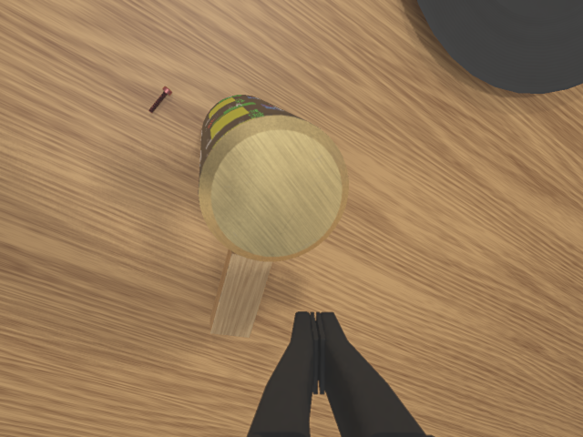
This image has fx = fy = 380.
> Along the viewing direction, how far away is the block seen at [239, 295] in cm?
27 centimeters
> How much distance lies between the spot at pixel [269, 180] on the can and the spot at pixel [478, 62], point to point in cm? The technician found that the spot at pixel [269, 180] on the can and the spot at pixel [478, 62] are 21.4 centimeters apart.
21.4 centimeters
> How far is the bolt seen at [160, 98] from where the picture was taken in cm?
24.1 centimeters
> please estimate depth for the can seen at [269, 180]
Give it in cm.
13.2 centimeters
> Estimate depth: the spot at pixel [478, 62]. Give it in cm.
26.4 centimeters
